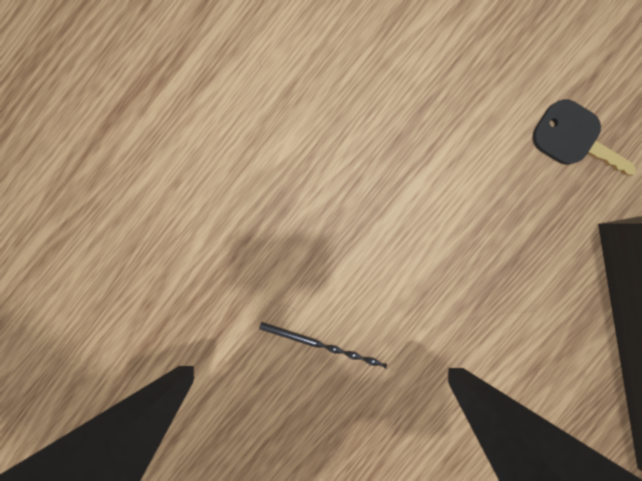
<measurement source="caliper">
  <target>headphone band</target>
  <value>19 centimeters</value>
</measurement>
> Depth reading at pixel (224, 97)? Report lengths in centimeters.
~20.1 cm.
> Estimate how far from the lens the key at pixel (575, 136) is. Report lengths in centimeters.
~19.4 cm.
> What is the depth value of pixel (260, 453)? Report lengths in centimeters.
~20.8 cm.
